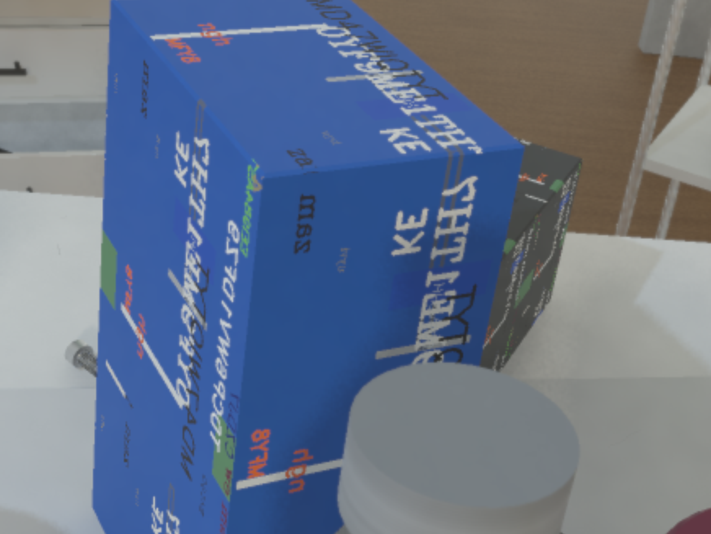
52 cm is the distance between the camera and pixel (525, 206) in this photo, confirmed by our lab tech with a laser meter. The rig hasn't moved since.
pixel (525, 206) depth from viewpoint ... 52 cm
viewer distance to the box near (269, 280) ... 30.7 cm
